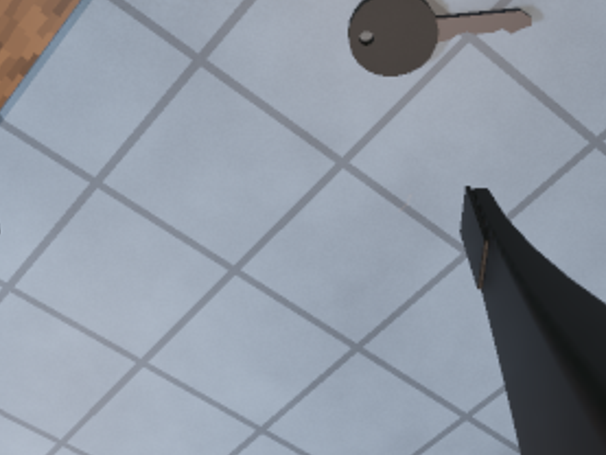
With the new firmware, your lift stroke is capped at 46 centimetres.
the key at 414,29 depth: 21 centimetres
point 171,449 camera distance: 31 centimetres
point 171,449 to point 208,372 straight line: 4 centimetres
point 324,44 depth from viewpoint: 21 centimetres
